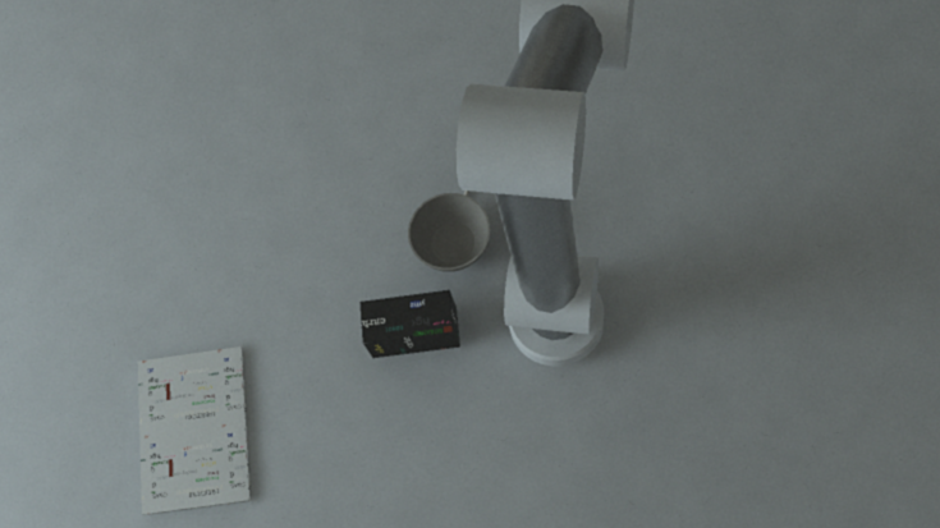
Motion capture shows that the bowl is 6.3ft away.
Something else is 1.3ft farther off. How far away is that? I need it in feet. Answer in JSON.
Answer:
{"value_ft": 7.6}
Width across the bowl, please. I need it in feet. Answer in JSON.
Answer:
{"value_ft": 0.4}
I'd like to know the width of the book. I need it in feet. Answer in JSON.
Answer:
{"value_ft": 0.5}
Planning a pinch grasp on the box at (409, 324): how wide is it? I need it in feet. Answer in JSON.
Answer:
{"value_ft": 0.3}
